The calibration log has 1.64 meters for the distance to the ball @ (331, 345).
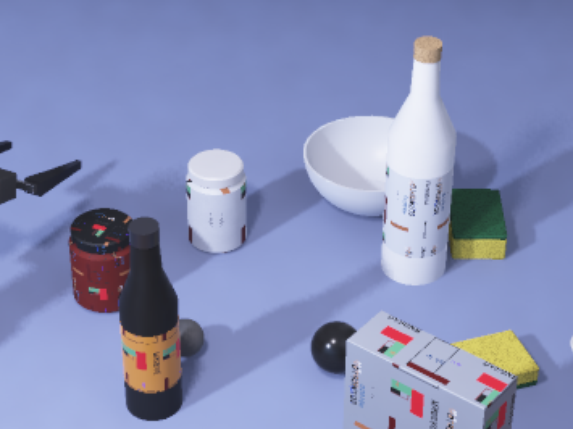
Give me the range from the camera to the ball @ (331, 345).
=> Using the given value, 1.64 meters.
